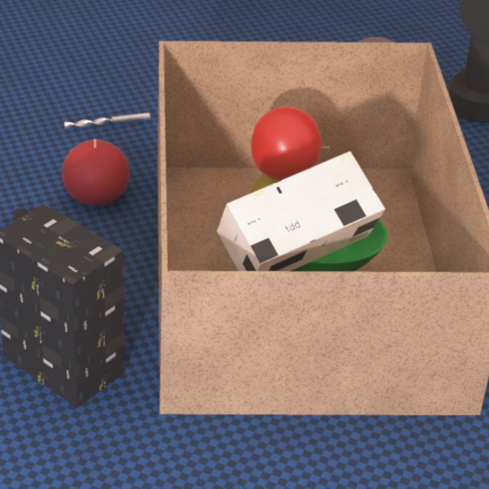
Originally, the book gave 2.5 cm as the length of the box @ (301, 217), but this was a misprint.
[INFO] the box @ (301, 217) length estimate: 14.6 cm
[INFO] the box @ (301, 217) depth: 118.1 cm
